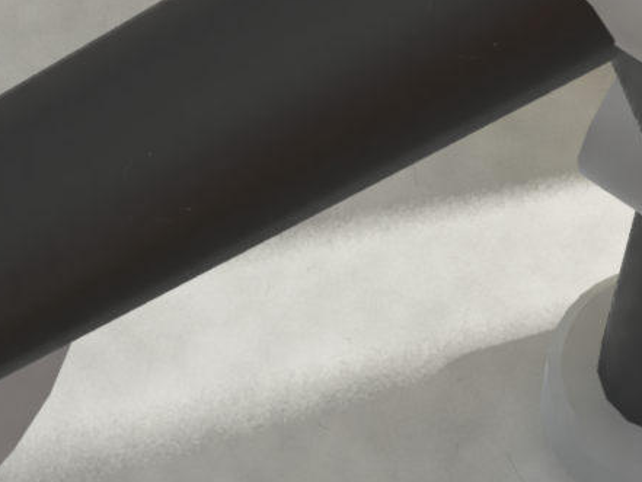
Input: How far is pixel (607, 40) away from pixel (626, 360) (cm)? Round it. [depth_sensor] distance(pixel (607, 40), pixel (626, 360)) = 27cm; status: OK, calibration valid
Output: 27
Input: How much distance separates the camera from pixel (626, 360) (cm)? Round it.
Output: 54
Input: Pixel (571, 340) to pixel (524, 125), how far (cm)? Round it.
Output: 9
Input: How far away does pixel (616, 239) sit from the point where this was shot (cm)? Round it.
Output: 62
